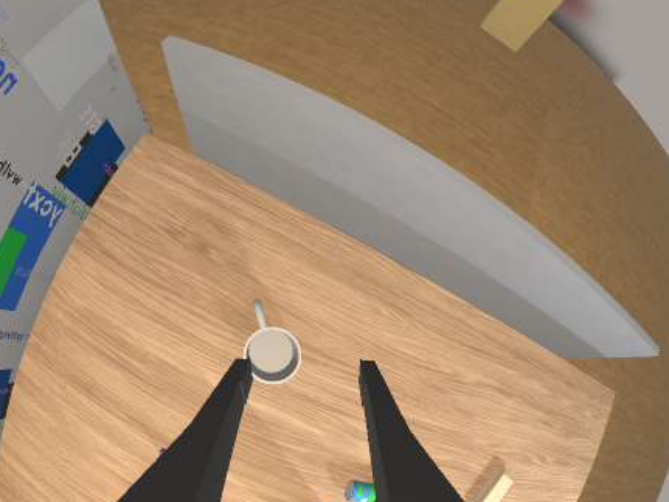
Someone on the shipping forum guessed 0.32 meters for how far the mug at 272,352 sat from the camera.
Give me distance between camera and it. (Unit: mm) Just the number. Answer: 407
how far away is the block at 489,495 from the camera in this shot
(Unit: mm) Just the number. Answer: 394
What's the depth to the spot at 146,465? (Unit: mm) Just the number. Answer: 327
